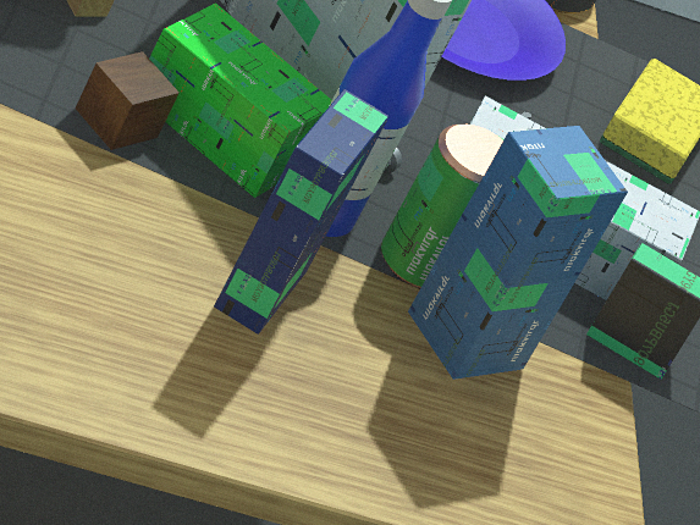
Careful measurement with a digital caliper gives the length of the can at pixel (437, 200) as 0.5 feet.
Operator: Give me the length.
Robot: 0.5 feet
